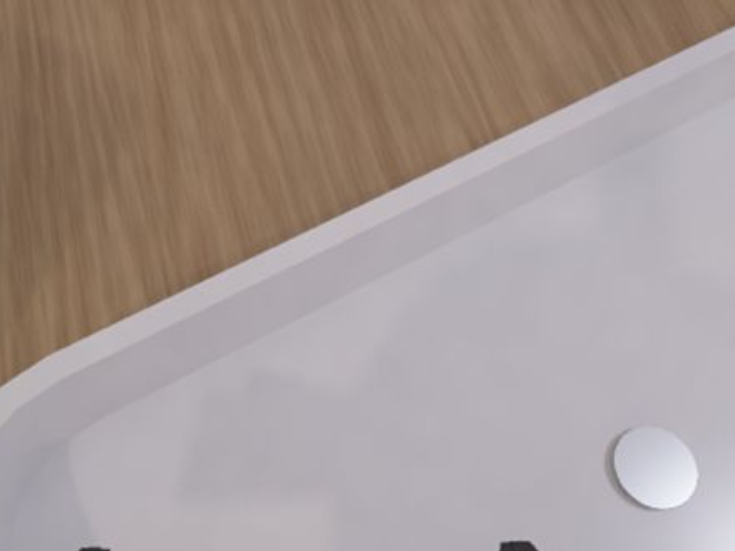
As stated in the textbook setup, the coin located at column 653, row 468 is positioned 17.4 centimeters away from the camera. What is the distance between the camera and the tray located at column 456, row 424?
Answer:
17.6 centimeters
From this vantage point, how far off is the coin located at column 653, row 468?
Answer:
17.4 centimeters
